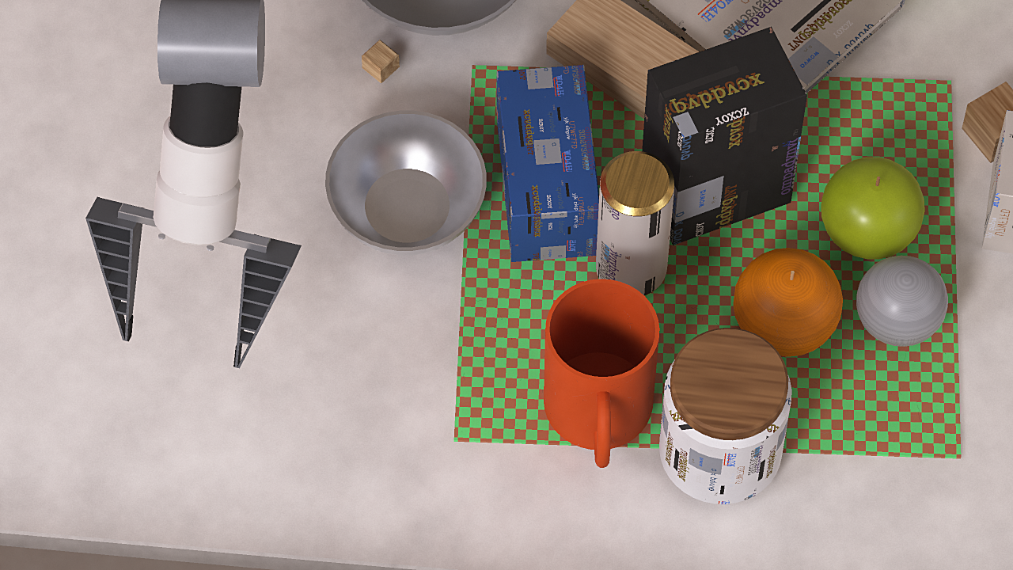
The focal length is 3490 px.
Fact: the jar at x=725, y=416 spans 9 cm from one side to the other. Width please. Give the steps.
True size ≈ 9.0 cm (your figure)
Answer: 9.0 cm
